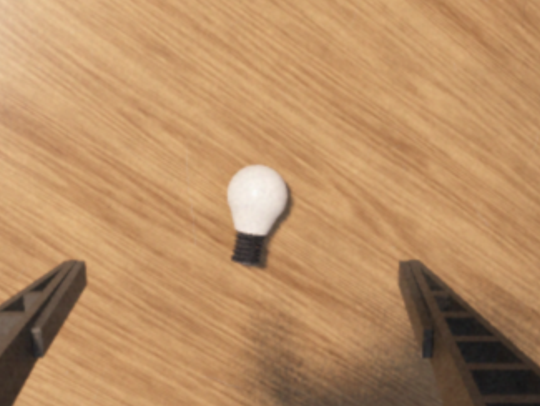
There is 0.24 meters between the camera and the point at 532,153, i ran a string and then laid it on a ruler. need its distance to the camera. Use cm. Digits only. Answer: 24
